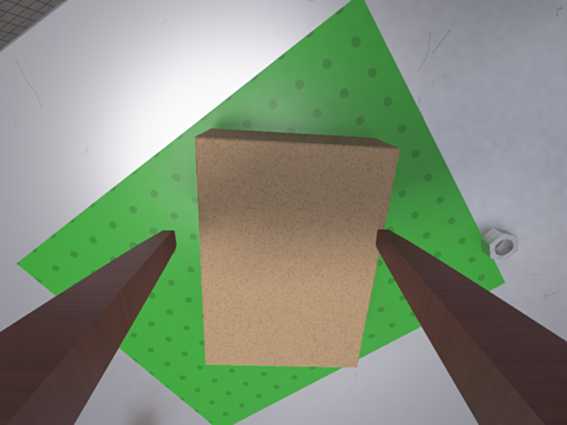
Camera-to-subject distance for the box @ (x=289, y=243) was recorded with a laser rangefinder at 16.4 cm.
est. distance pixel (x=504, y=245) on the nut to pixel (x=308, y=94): 17.6 cm
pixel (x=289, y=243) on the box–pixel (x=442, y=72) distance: 13.5 cm
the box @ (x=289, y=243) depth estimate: 16.4 cm
